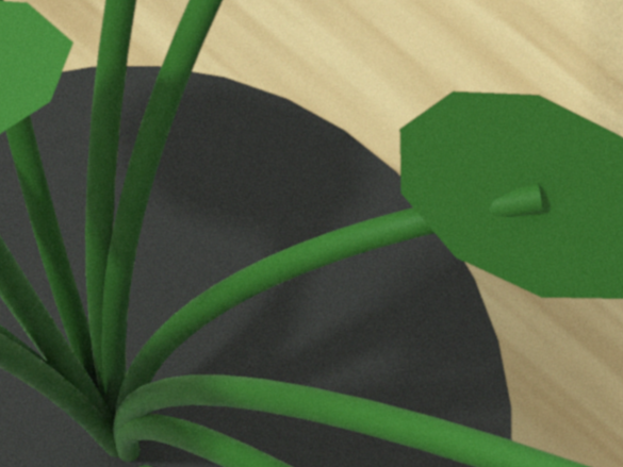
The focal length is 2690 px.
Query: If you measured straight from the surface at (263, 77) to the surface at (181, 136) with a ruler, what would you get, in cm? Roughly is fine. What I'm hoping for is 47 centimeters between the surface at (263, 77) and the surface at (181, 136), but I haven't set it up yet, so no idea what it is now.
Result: 13 centimeters
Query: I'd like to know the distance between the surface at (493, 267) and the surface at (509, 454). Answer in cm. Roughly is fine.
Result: 6 centimeters
